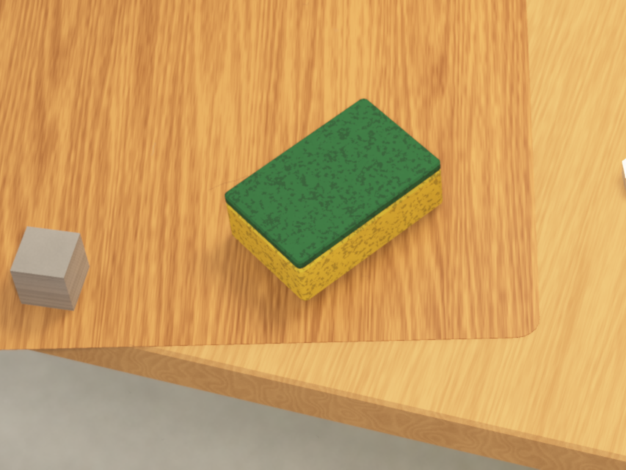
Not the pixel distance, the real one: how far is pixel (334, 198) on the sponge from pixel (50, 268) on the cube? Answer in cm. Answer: The distance is about 14.6 cm.
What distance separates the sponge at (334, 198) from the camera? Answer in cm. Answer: About 103.3 cm from the camera.
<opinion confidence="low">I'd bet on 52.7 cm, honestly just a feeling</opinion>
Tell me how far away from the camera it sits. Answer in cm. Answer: 103.3 cm, roughly.
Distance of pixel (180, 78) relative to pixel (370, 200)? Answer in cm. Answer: Straight line: 16.4 cm.
